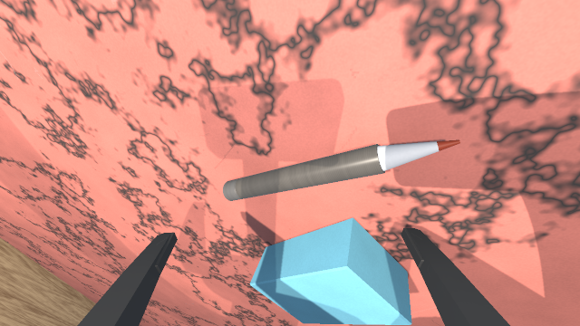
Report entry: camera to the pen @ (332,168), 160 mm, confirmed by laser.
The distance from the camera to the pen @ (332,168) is 160 mm.
